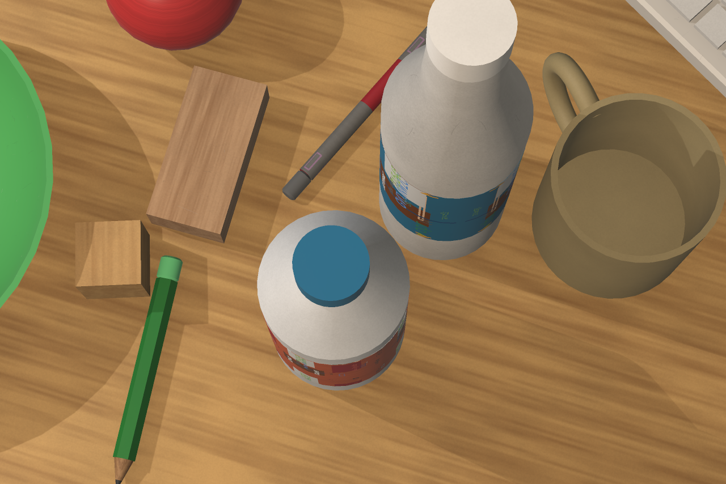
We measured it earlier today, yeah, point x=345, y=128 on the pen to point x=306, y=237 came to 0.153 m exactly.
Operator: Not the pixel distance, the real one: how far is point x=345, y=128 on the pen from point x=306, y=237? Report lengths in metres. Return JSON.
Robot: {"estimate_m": 0.153}
